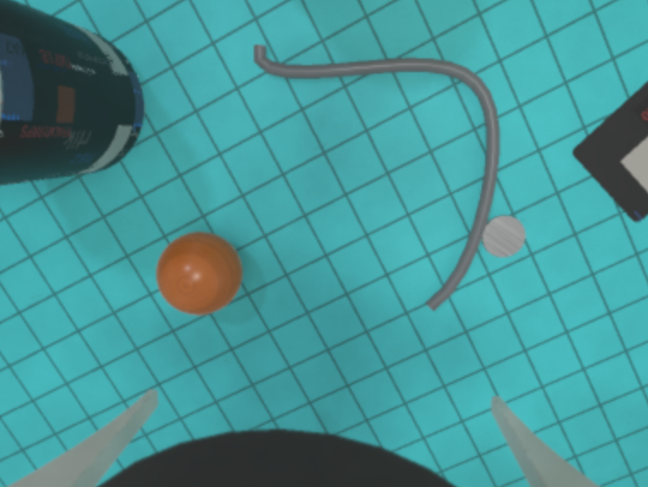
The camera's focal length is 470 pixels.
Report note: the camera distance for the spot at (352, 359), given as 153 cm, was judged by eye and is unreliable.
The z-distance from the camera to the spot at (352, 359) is 27.5 cm.
